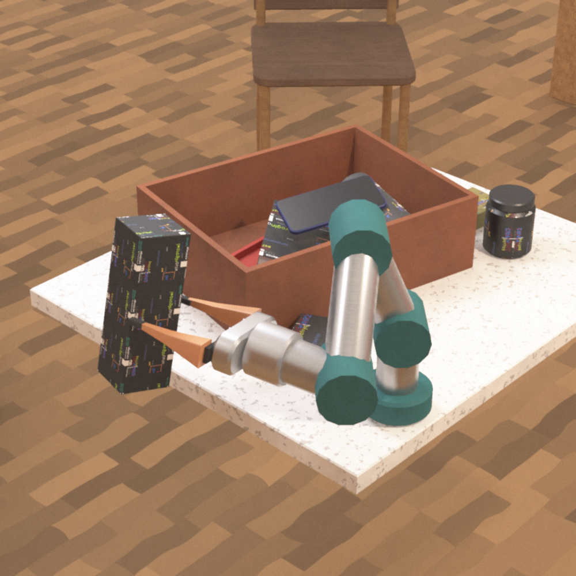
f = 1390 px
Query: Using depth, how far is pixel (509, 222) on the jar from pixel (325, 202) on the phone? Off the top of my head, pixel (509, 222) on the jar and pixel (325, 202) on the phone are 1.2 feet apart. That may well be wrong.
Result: 0.9 feet.
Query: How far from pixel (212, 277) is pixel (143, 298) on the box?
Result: 0.9 feet.
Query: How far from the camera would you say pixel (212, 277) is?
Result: 6.3 feet.
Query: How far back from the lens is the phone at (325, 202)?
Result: 6.6 feet.
